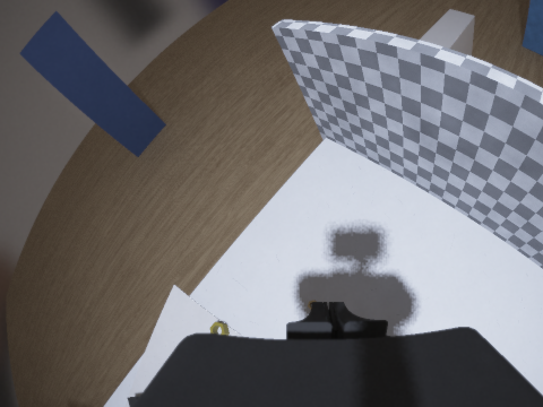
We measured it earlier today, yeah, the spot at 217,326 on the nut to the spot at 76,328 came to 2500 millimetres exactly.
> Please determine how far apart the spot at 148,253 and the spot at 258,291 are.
1589 millimetres
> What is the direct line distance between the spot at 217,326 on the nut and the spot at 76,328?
2500 millimetres
